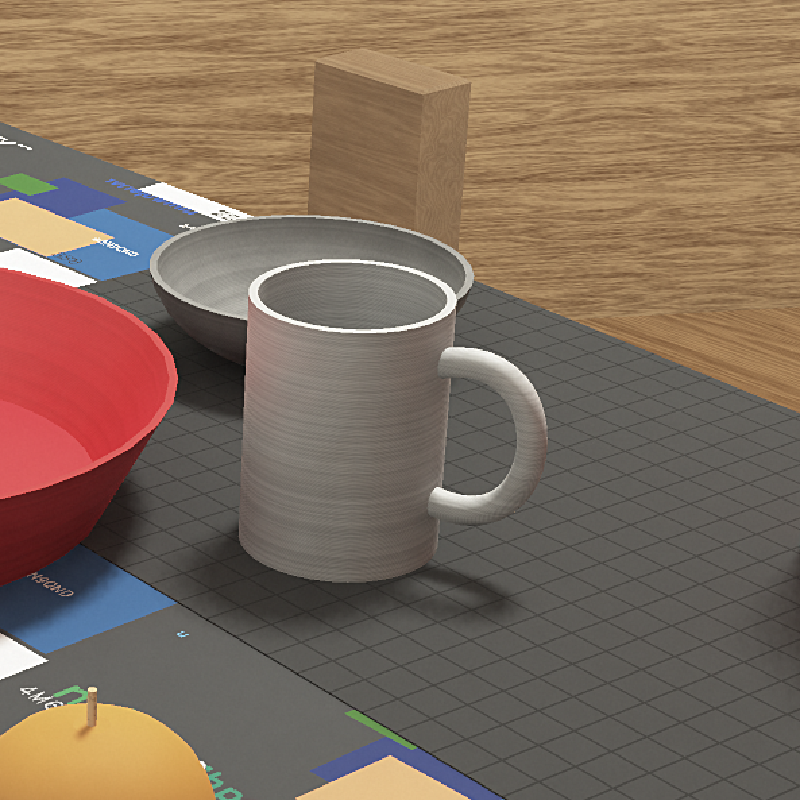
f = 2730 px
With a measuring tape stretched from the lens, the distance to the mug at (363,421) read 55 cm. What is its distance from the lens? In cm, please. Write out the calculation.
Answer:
Distance from the camera ≈ 55.0 cm (given)
Answer: 55.0 cm
